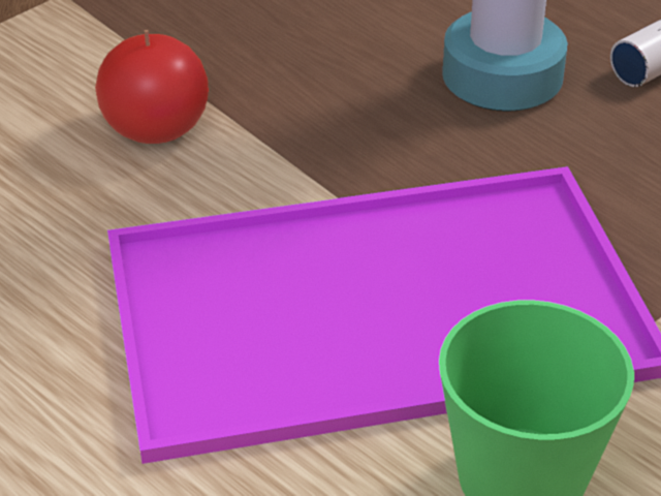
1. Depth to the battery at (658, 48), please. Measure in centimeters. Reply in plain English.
The distance between the lens and the battery at (658, 48) is 93cm.
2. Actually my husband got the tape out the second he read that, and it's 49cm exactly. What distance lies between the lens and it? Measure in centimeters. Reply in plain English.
The range from the camera to the battery at (658, 48) is 49cm.
